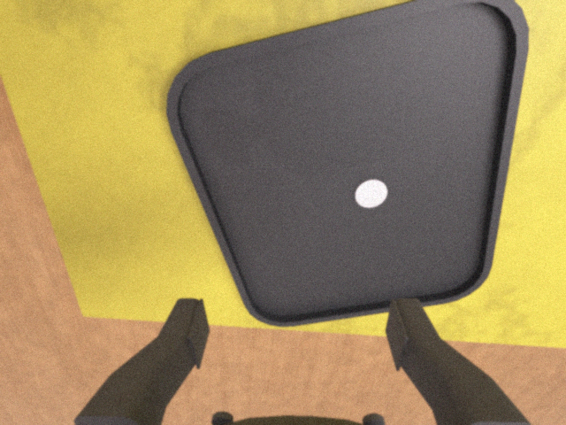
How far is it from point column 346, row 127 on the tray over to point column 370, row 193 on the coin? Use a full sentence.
Going straight from point column 346, row 127 on the tray to point column 370, row 193 on the coin covers 5.1 cm.

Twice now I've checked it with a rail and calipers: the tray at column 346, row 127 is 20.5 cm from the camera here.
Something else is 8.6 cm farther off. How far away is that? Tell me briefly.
That comes to 29.1 cm.

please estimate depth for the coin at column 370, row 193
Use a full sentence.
The camera is separated from the coin at column 370, row 193 by 22.9 cm.

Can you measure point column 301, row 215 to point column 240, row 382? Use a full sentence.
As the crow flies, point column 301, row 215 to point column 240, row 382 is 159.5 cm.

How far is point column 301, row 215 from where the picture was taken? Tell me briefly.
Point column 301, row 215 is at a depth of 24.1 cm.

